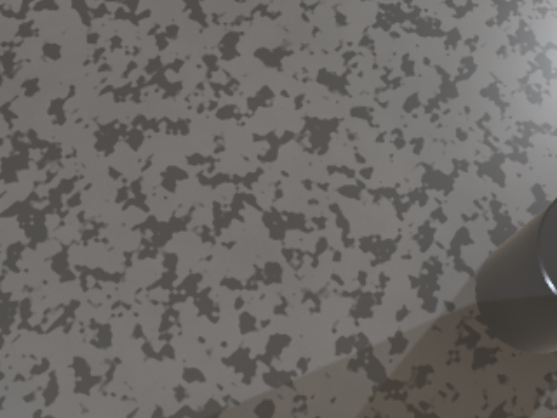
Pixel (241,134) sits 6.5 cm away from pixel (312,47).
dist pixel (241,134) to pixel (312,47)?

6.5 cm

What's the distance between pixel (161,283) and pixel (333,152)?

Around 11.2 cm

